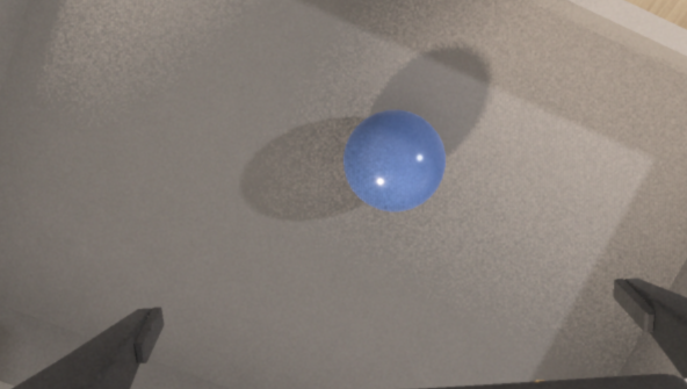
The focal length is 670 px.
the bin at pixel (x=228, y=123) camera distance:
276 millimeters
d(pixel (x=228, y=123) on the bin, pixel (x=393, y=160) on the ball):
76 millimeters
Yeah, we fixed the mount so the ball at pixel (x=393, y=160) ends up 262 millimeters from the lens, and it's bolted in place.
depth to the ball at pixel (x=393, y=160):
262 millimeters
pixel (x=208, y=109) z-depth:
297 millimeters
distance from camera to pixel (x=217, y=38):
289 millimeters
